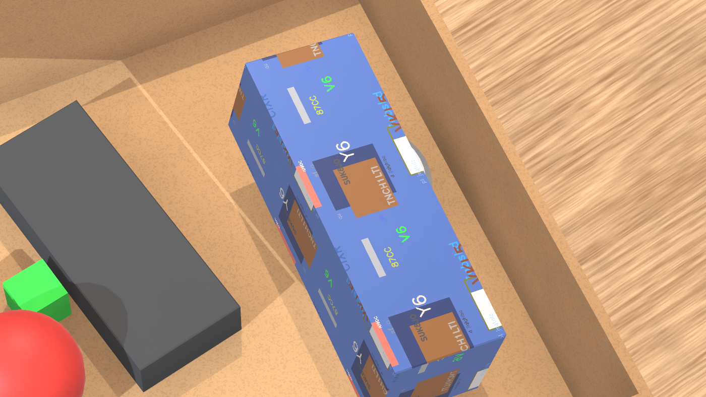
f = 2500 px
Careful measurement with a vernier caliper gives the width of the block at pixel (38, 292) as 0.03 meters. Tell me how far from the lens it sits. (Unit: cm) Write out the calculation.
Actual size = 3.0 cm (as stated)
Endpoints: (18, 309), (60, 284)
Size in the image = √((60 − 18)² + (309 − 284)²) = 49 px
Depth = focal length × actual size / size in the image = 2500 × 3.0 / 49 = 153.1 cm
